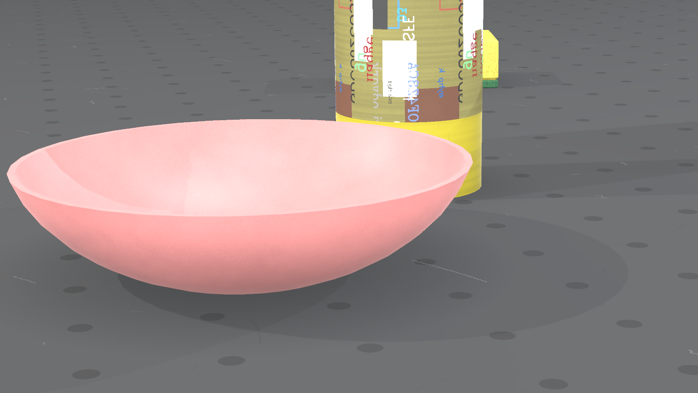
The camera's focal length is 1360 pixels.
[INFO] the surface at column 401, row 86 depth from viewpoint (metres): 0.664
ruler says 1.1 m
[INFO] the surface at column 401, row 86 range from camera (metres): 1.1
